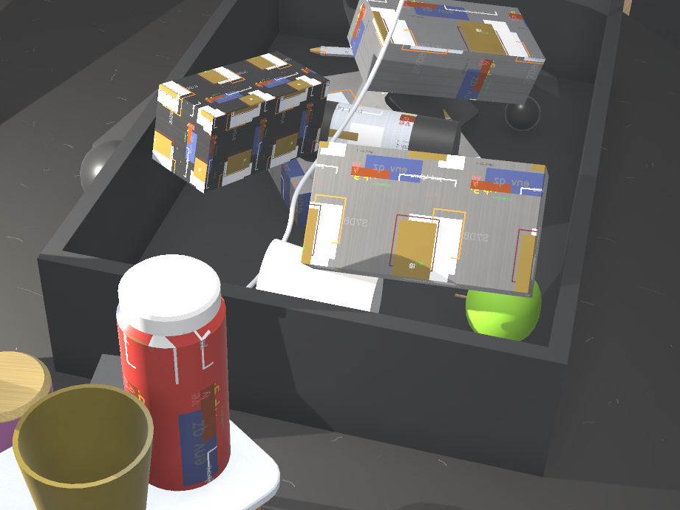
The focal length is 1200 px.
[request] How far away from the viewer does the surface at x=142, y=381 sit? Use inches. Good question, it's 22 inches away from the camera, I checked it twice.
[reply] 22 inches.
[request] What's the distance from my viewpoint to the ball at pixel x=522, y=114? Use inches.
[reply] 39.3 inches.
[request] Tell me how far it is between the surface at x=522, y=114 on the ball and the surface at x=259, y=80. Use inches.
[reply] 10.6 inches.
